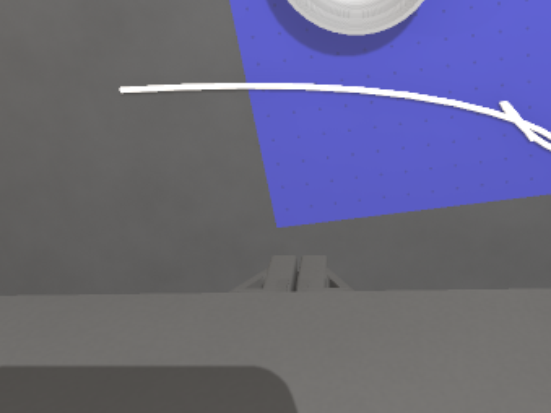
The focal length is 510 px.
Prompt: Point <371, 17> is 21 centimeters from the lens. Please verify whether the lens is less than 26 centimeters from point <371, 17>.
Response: Yes.

